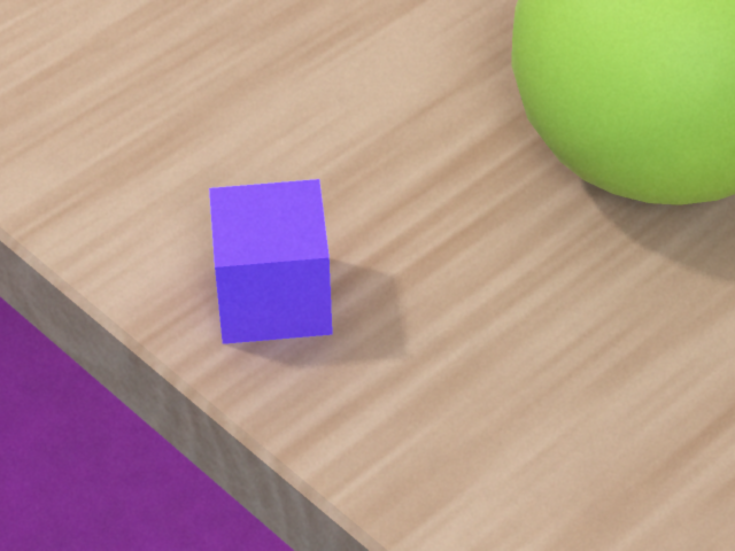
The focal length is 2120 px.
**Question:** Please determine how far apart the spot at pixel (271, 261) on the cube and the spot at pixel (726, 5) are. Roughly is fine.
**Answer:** 0.12 metres

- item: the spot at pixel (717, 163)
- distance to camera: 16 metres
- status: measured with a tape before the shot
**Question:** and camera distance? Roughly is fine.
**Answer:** About 0.5 metres, going by the photo. Is 16 metres a typo?

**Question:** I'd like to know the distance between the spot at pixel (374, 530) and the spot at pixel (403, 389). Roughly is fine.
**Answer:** 0.04 metres

